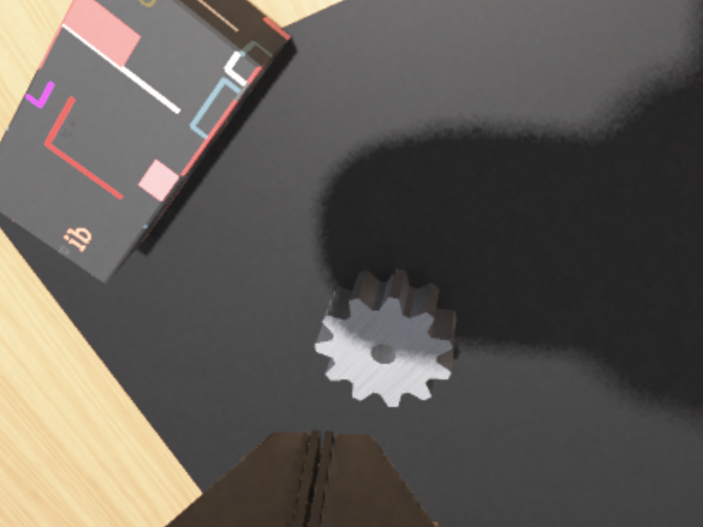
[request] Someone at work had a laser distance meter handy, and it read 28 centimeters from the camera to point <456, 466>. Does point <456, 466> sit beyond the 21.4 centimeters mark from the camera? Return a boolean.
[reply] True
